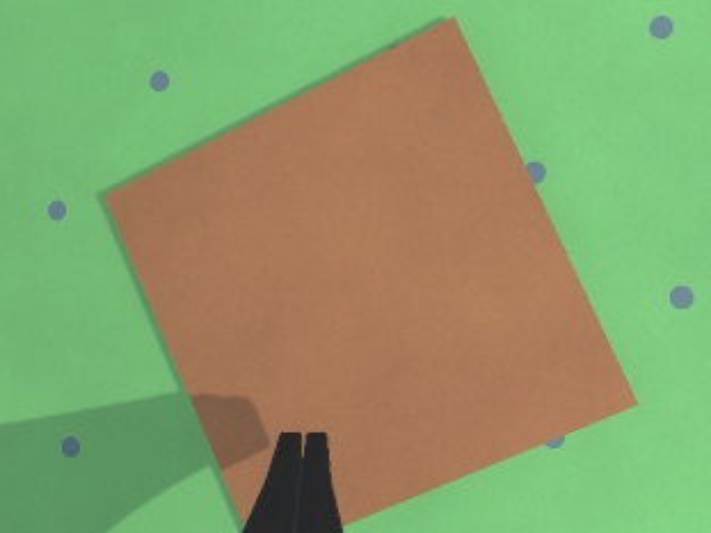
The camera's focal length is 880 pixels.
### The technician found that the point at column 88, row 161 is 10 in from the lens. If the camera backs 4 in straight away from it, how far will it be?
It works out to 14 in.

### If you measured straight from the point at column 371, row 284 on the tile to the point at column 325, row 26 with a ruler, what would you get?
It comes to 2.8 in.

